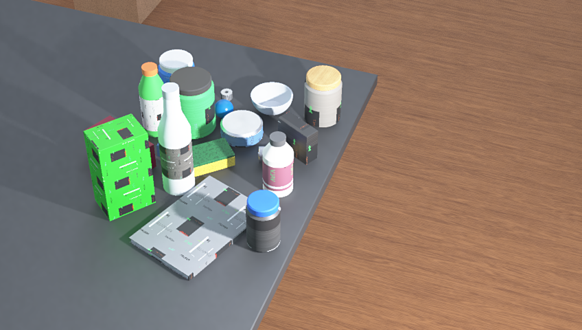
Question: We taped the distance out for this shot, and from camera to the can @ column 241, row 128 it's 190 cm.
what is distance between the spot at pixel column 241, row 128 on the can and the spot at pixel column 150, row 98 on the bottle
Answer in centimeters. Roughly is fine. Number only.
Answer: 19

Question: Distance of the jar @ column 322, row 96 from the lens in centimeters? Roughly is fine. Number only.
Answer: 190

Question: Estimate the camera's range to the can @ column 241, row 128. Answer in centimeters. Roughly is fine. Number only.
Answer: 190

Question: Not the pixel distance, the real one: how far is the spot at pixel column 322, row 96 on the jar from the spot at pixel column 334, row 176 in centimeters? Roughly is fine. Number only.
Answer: 89

